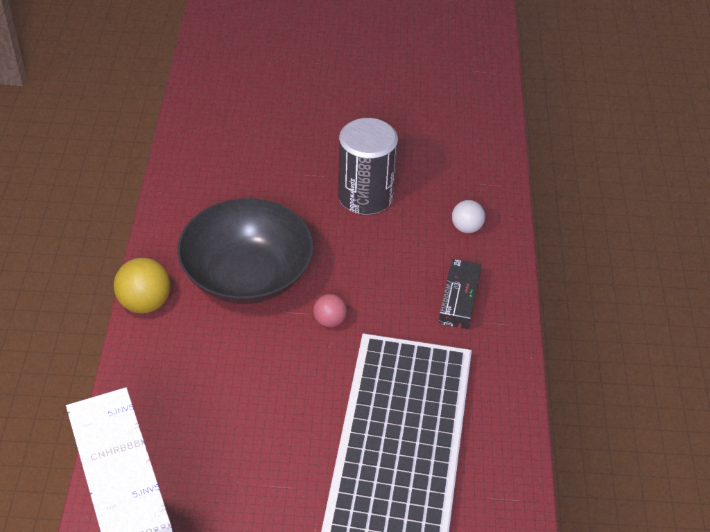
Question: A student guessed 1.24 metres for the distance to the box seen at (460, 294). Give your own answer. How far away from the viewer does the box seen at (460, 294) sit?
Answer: About 1.37 metres

